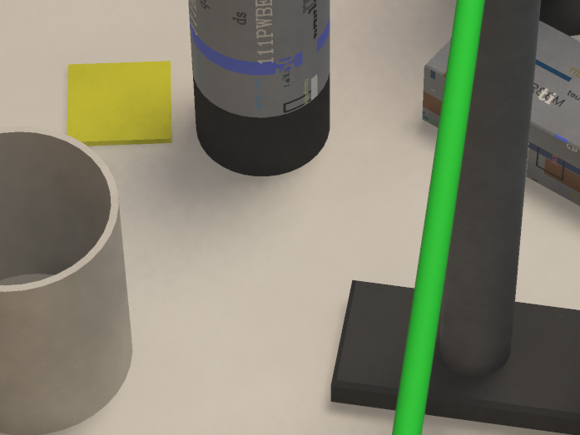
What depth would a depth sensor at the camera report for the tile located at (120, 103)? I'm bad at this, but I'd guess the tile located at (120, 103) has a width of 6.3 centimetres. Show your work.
Physical size: about 4.6 cm
Endpoints: (67, 105), (170, 101)
Apparent size = sqrt((170 - 67)^2 + (105 - 101)^2) = 103 px
Focal length: about 2730 px
Distance from the camera = focal length * physical size / apparent size = 2730 * 4.6 / 103 = 121.9 cm
